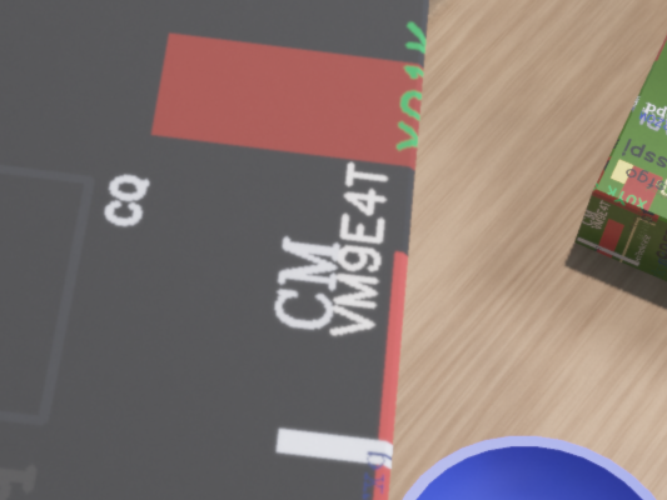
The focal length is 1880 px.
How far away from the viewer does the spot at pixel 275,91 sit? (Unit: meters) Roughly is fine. About 0.23 m from the camera.
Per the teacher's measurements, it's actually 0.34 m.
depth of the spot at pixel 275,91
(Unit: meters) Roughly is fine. No need to estimate: it's 0.34 m.
